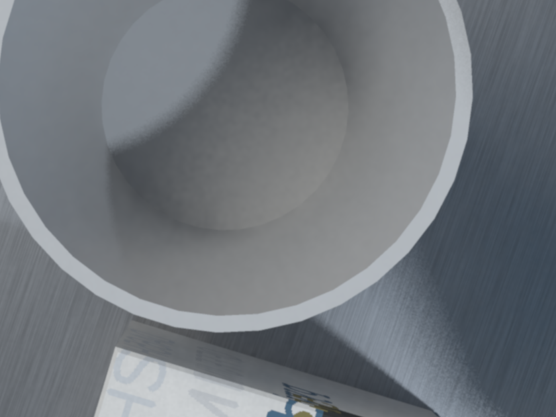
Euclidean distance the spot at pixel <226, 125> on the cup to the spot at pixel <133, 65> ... 0.025 m.
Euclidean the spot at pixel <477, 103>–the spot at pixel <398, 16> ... 0.065 m.
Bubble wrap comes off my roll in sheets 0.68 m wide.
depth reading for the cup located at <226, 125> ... 0.389 m.
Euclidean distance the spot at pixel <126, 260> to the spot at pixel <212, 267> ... 0.025 m.
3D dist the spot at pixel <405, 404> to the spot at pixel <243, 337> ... 0.04 m.
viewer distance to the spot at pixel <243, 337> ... 0.394 m.
